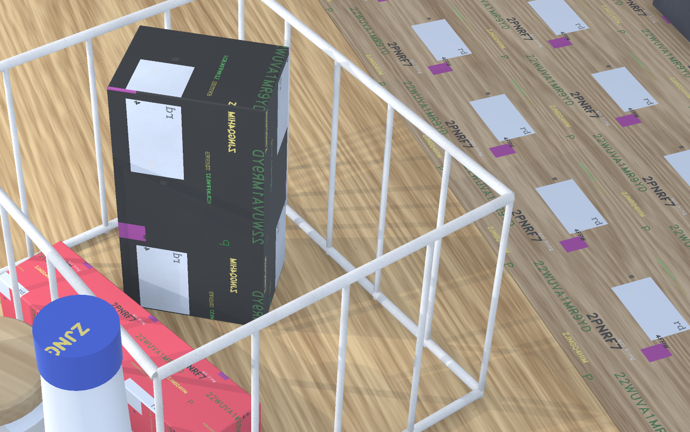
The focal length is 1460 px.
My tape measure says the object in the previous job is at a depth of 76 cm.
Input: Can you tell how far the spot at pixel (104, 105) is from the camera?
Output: 108.6 cm
